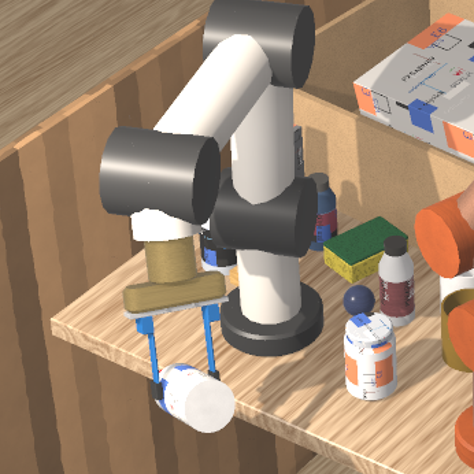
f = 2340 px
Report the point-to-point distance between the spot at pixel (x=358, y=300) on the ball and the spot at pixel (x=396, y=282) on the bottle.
That's roughly 7 centimetres.
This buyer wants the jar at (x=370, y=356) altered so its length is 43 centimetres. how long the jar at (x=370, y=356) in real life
Roughly 11 centimetres at its longest.
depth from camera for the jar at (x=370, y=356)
Looks like 293 centimetres.
